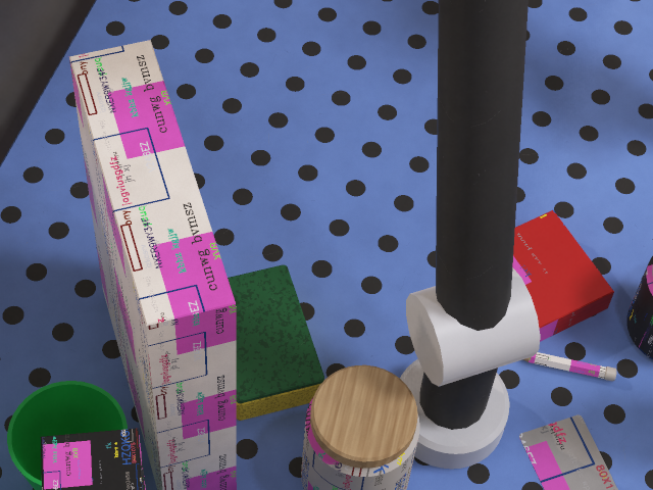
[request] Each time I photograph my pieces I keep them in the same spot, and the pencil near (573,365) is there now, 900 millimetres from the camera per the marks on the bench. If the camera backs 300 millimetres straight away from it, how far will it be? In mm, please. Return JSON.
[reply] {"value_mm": 1200}
